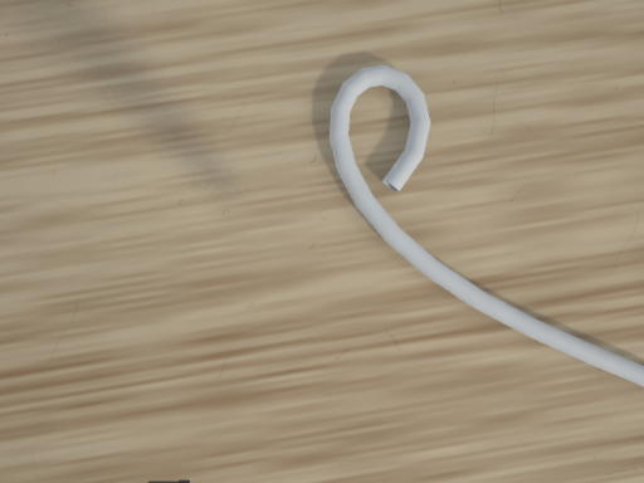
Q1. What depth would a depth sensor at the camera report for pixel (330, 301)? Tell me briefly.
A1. Measured from the camera, pixel (330, 301) is 17 centimetres away.

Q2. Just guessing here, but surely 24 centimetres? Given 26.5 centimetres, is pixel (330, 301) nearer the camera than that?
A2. yes

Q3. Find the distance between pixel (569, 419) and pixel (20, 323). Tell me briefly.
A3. In the real scene, pixel (569, 419) and pixel (20, 323) are separated by 19.1 centimetres, point to point.

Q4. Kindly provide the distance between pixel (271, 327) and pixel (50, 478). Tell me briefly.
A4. Going straight from pixel (271, 327) to pixel (50, 478) covers 9 centimetres.

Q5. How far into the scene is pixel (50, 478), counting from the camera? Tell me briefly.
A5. Pixel (50, 478) has a depth from the camera of 16.7 centimetres.

